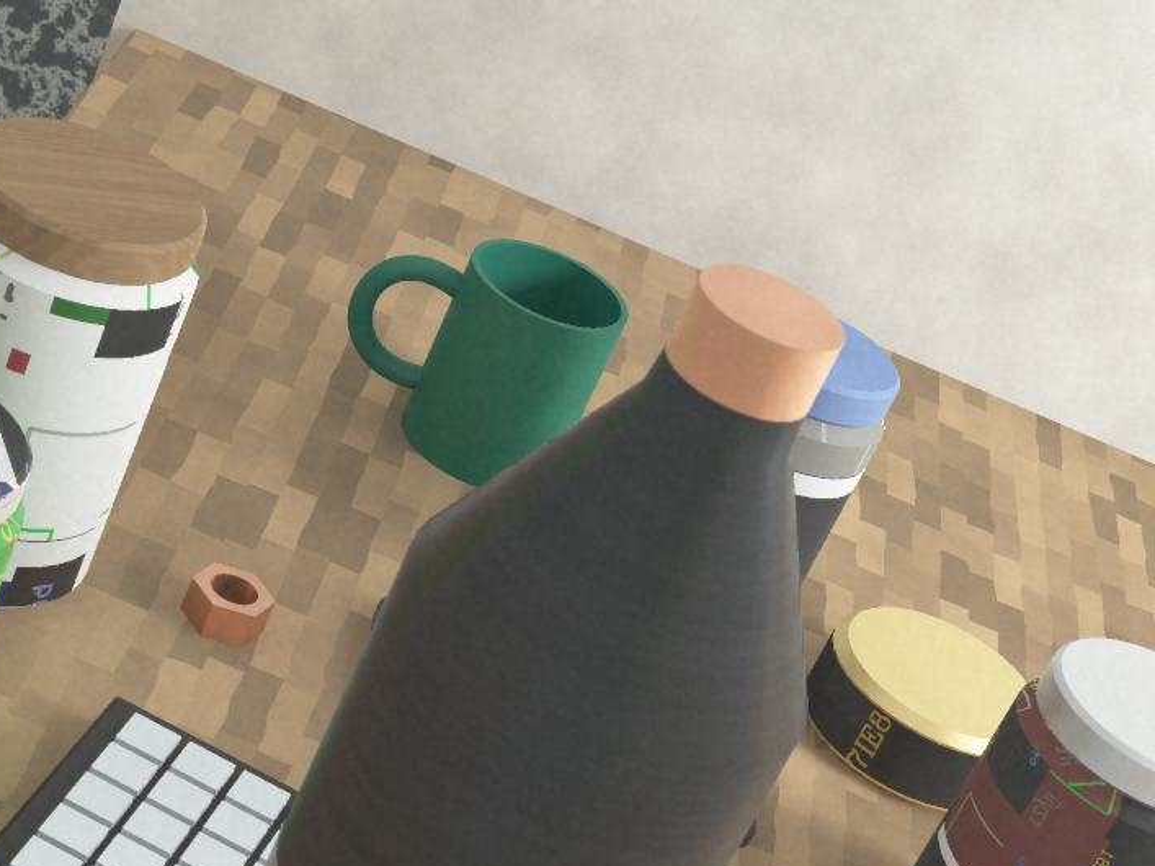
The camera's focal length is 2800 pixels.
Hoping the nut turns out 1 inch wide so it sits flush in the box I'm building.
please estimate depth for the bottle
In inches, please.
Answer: 20.9
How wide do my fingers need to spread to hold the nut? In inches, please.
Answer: 1.1
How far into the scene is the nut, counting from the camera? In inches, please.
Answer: 36.8
